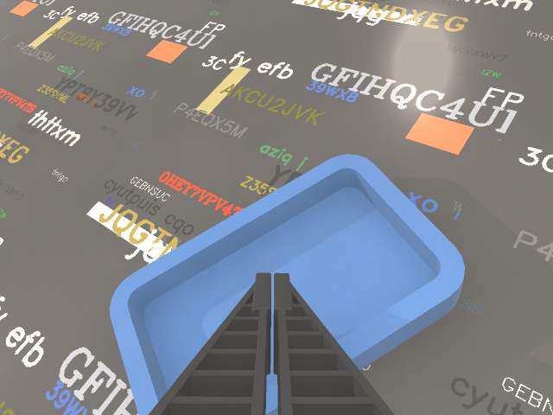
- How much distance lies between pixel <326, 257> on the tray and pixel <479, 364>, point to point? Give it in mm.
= 63
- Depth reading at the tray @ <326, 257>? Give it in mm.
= 170
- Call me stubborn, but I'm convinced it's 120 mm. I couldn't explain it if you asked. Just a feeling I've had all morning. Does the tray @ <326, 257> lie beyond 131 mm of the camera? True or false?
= True
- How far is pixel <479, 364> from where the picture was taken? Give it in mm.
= 139
